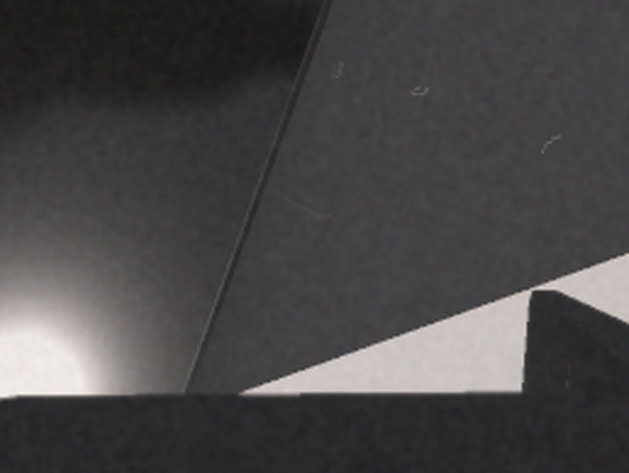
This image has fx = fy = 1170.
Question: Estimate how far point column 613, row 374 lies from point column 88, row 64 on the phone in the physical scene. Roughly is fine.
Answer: 5 inches

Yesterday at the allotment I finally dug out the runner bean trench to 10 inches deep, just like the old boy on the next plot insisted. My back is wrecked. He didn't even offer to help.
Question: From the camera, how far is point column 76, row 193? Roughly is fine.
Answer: 8 inches

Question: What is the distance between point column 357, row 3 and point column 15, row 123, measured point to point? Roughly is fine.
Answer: 3 inches

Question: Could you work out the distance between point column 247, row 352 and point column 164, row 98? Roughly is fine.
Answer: 2 inches

